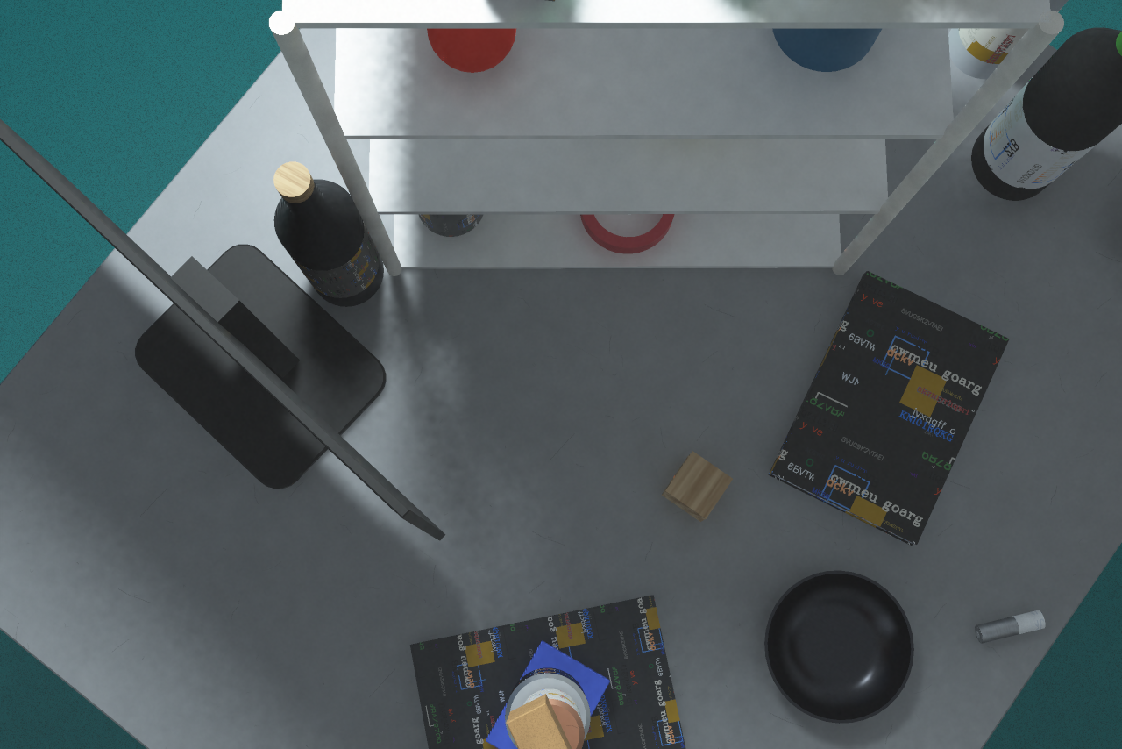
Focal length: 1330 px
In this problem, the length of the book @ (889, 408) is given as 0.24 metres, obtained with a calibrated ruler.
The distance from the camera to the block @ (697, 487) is 1.33 metres.
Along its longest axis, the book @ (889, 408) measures 0.24 metres.
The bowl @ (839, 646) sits 1.35 metres from the camera.
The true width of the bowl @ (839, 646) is 0.15 metres.
